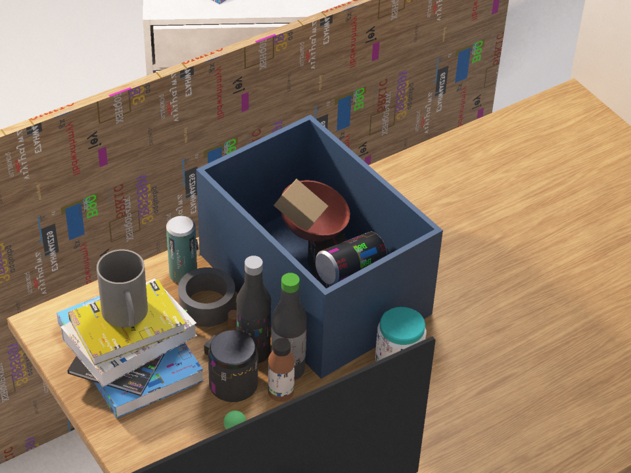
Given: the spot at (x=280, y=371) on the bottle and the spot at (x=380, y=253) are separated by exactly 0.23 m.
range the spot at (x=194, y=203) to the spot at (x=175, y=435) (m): 0.58
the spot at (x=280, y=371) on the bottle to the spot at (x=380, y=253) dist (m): 0.23
